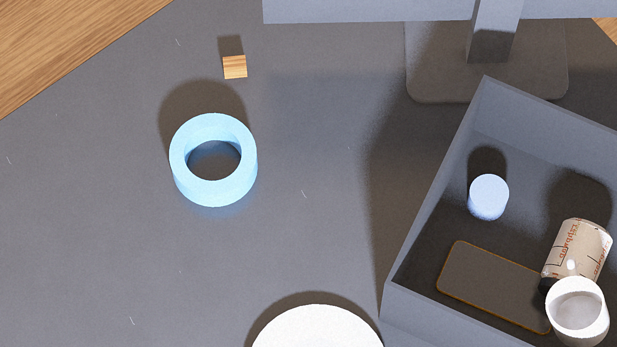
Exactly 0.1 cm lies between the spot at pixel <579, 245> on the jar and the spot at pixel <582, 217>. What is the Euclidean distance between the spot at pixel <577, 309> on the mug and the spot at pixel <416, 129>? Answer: 0.34 m
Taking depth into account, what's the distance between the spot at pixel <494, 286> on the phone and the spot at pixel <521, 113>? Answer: 0.23 m
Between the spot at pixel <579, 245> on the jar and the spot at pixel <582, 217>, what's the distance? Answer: About 0.1 m, going by the photo. Is 0.1 cm a typo?
